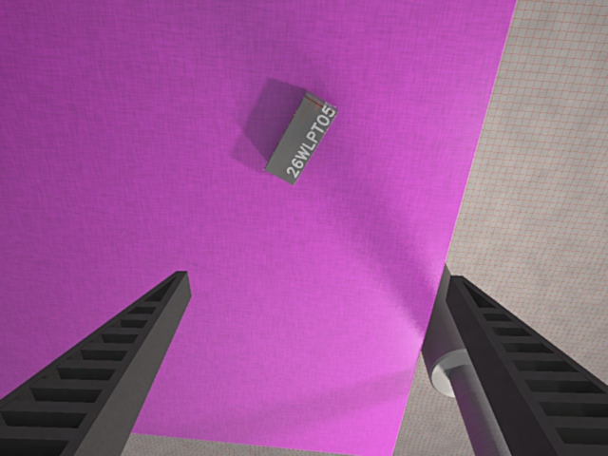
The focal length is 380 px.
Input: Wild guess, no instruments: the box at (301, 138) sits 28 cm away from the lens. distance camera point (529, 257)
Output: 122.1 cm
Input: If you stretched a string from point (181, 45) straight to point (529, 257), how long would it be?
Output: 122.6 cm
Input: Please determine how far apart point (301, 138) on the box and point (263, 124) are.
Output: 4.9 cm
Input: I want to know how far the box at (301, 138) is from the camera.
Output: 37.5 cm
